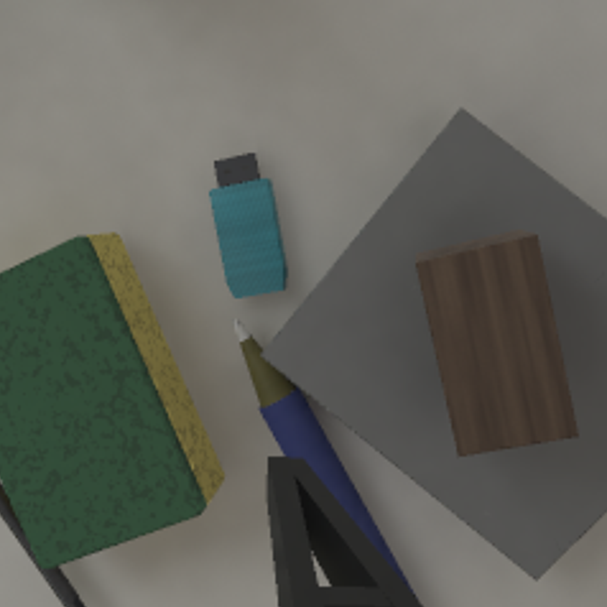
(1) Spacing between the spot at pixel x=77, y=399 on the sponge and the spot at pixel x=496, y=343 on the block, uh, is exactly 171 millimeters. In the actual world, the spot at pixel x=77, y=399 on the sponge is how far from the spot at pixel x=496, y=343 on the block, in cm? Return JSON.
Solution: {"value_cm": 17.1}
